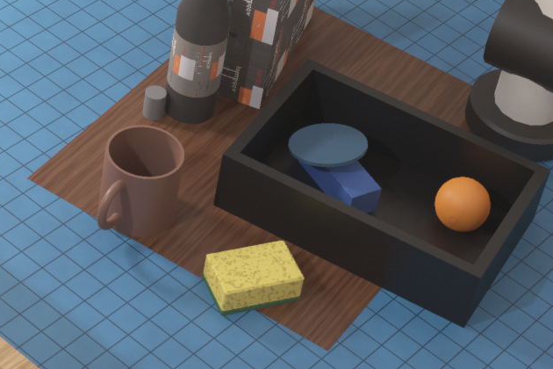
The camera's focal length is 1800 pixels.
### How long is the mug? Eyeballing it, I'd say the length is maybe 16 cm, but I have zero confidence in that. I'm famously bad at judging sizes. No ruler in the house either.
I make the mug about 12 cm.

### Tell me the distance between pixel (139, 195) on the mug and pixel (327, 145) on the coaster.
~24 cm

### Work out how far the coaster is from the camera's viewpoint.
The camera is 196 cm from the coaster.

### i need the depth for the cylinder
Approximately 201 cm.

